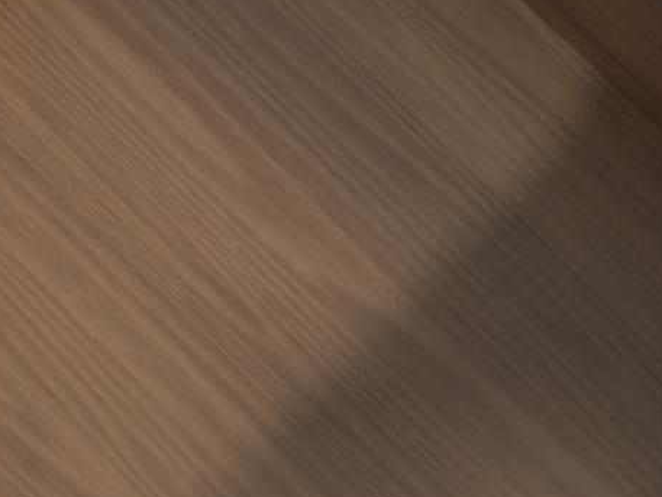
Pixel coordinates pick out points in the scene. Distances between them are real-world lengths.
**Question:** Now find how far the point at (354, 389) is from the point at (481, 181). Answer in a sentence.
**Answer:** The straight-line distance between the point at (481, 181) and the point at (354, 389) is 5.6 centimeters.

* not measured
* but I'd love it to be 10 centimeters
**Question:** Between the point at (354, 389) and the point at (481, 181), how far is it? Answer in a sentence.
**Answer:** The straight-line distance between the point at (481, 181) and the point at (354, 389) is 5.6 centimeters.

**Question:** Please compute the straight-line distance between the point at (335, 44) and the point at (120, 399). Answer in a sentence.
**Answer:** A string stretched from the point at (335, 44) to the point at (120, 399) would measure 9.6 centimeters.

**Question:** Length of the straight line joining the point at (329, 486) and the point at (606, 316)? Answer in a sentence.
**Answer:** The Euclidean distance from the point at (329, 486) to the point at (606, 316) measures 7.4 centimeters.

